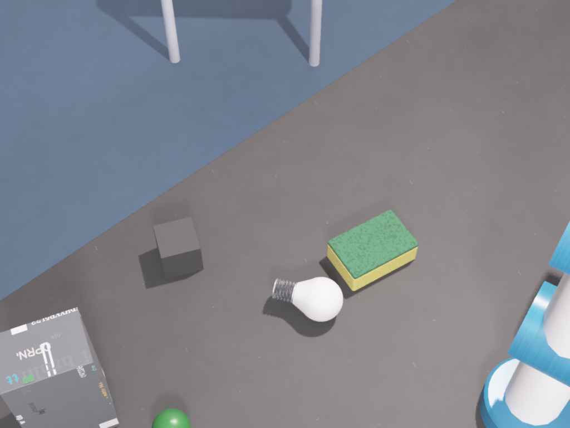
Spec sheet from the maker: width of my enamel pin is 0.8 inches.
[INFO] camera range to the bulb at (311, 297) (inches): 39.9
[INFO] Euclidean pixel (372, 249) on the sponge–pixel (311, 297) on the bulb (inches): 4.2
